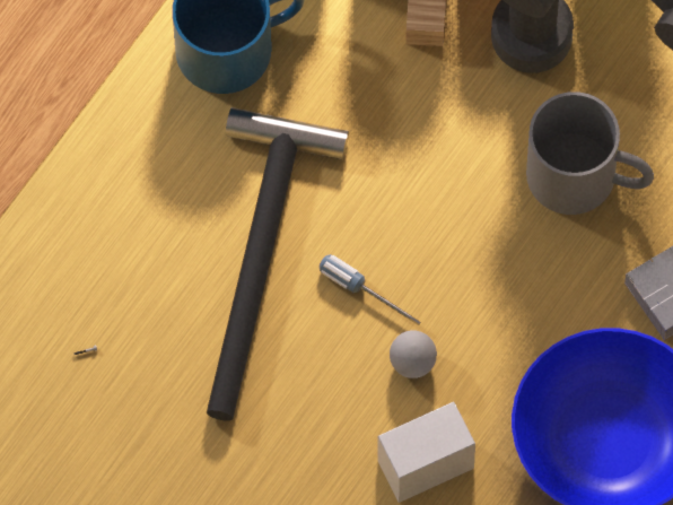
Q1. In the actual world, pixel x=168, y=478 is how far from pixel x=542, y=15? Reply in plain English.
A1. Around 0.53 m, point to point.

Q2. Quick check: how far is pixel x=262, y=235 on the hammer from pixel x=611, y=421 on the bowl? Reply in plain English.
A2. I get 0.36 m.

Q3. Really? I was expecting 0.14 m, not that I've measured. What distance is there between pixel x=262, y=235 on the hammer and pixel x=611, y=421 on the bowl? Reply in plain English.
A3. Approximately 0.36 m.

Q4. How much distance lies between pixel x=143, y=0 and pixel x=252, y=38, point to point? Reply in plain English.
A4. Looks like 0.74 m.

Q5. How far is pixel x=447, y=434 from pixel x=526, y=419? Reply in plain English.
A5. It's about 0.09 m.

